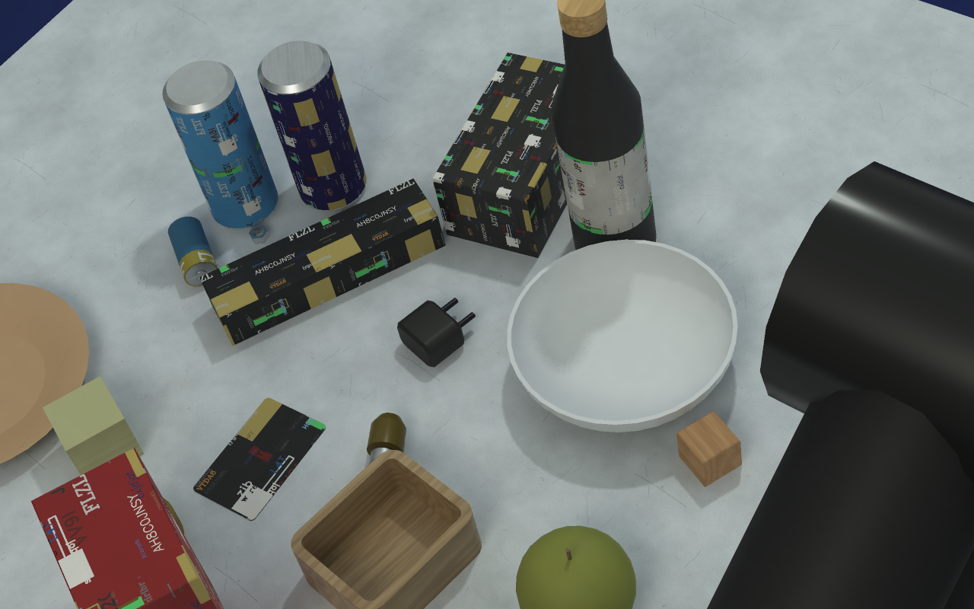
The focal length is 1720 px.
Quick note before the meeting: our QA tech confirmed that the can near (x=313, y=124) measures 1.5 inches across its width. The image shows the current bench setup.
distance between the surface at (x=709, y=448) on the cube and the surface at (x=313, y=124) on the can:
10.8 inches
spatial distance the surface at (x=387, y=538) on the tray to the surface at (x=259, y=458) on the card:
3.4 inches
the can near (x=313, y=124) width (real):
1.5 inches
